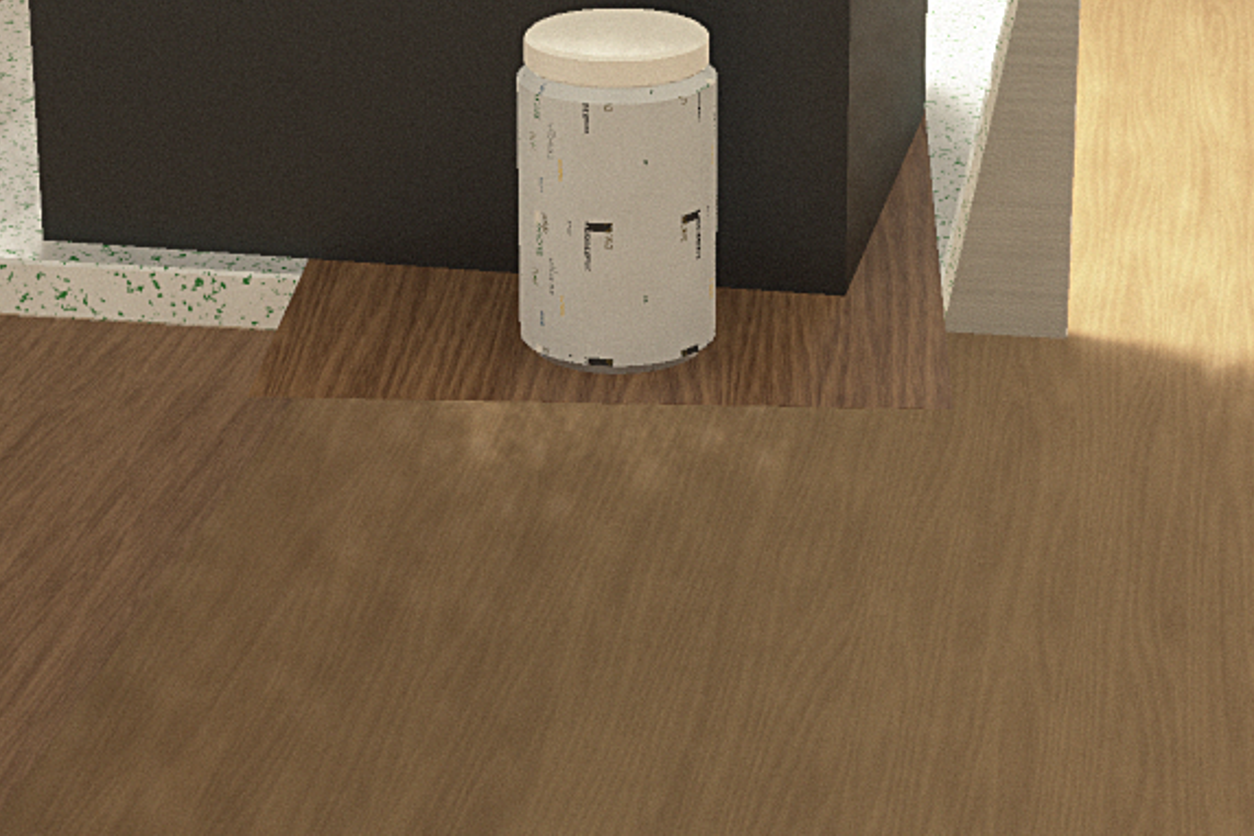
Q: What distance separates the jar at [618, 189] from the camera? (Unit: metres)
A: Approximately 1.43 m
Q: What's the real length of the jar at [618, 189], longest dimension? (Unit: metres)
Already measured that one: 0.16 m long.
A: 0.16 m
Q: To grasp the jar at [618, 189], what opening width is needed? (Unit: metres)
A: Approximately 0.09 m
